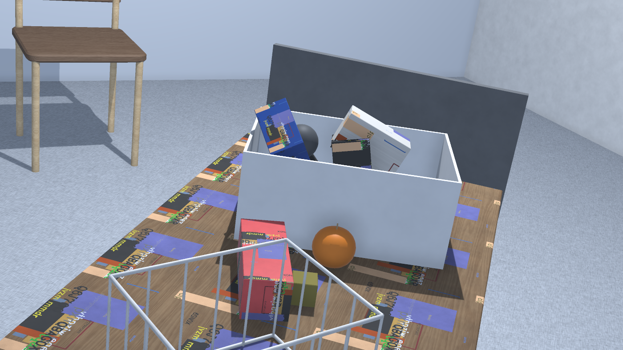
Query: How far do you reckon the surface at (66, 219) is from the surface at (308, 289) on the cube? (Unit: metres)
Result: About 1.69 m
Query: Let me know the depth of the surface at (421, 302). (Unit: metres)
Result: About 1.33 m
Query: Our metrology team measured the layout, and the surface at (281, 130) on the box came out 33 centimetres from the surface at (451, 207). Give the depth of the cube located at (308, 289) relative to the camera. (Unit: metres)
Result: About 1.27 m
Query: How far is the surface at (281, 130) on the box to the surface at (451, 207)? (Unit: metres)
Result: 0.33 m
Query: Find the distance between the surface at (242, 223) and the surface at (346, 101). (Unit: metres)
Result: About 0.77 m
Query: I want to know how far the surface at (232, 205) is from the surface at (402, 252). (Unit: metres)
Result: About 0.36 m
